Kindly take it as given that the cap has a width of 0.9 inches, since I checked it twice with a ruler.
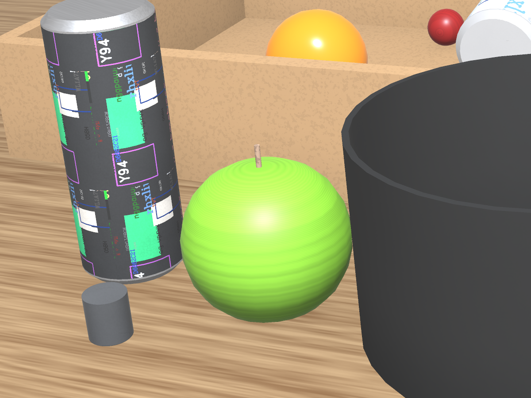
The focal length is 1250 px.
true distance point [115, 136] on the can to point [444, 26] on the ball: 16.4 inches.
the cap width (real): 0.9 inches.
